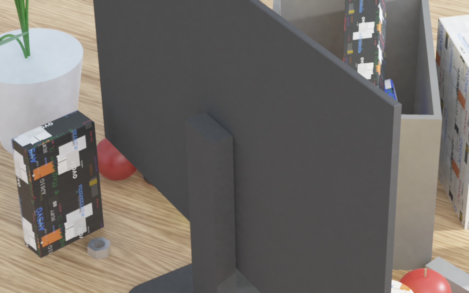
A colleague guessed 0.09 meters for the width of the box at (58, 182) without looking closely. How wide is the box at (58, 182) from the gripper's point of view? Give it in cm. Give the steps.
Depth: about 172.4 cm
Endpoints: (18, 189), (99, 178)
Span in the image = sqrt((99 - 18)^2 + (189 - 178)^2) = 82 px
Focal length: about 1410 px
True span = depth * span in the image / focal length = 172.4 * 82 / 1410 = 10.0 cm
